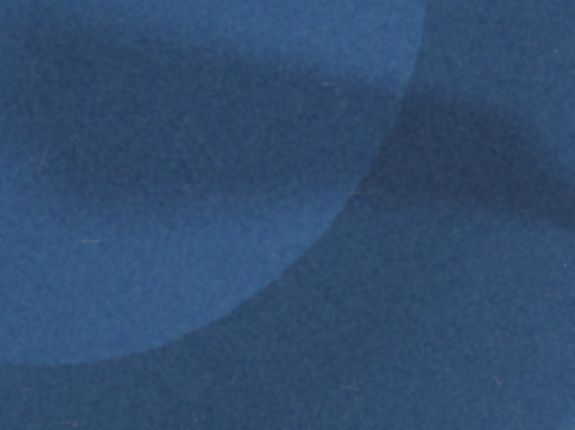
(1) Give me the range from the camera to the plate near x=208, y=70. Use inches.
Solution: The plate near x=208, y=70 sits about 7.2 inches away.
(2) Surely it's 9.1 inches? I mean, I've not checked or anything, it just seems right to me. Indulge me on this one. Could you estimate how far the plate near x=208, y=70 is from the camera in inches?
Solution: Its depth is about 7.2 inches.
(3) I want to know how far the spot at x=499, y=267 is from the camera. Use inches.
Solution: 5.8 inches, roughly.
